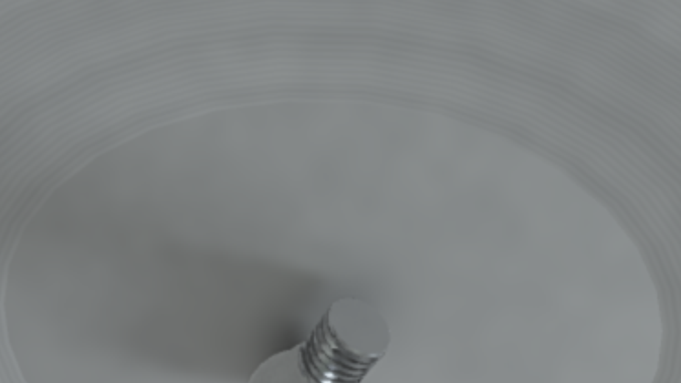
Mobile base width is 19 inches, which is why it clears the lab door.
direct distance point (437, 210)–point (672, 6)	2.2 inches.
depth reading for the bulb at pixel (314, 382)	5.8 inches.
